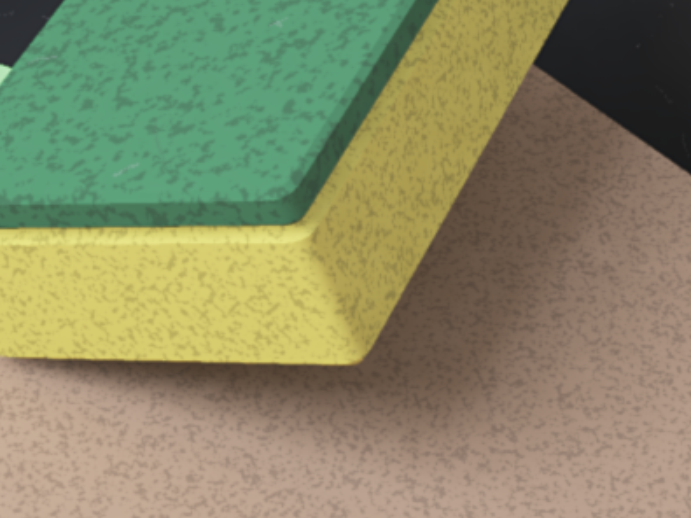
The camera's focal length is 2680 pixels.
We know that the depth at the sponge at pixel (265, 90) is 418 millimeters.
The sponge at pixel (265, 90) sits 418 millimeters from the camera.
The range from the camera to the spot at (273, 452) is 437 millimeters.
